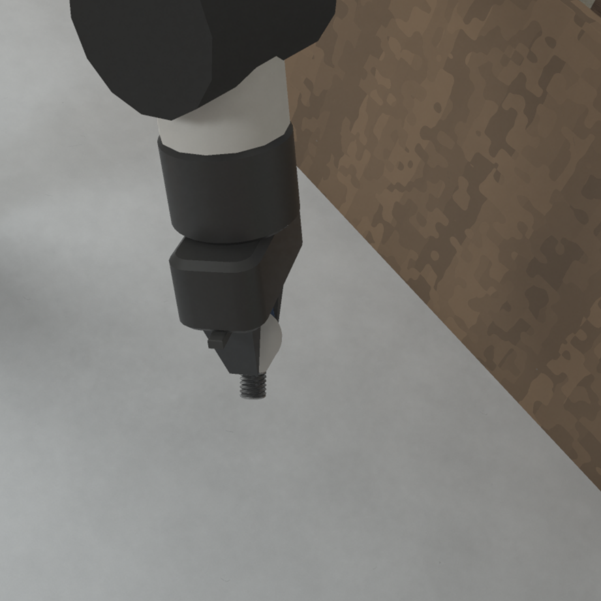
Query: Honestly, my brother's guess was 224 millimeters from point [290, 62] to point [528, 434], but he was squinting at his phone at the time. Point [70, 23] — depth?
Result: 1094 millimeters.
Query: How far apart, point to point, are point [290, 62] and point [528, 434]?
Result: 454 millimeters.
